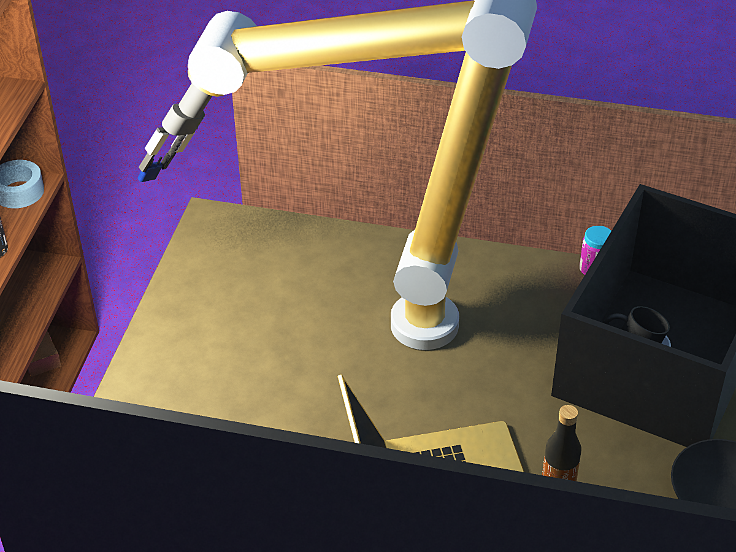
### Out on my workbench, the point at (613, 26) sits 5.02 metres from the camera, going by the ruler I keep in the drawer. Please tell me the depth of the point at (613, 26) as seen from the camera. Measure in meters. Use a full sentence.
The distance from the camera to the point at (613, 26) is 5.02 metres.

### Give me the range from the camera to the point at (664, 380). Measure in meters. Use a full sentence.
Seen from the camera, the point at (664, 380) lies at a depth of 2.68 metres.

